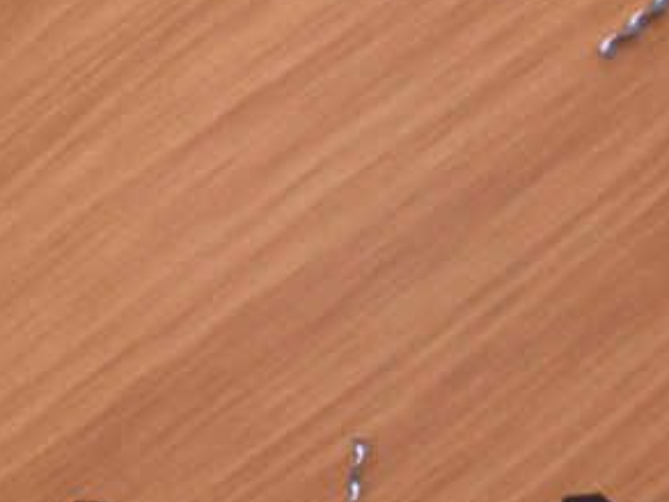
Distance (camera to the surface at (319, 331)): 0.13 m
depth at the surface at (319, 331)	0.13 m
